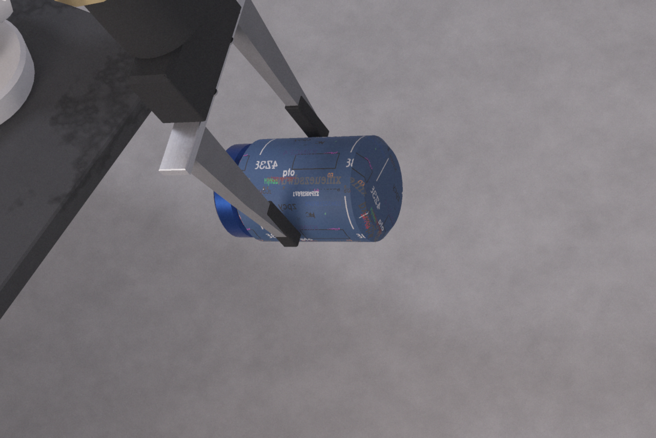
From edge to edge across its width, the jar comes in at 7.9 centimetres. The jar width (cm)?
7.9
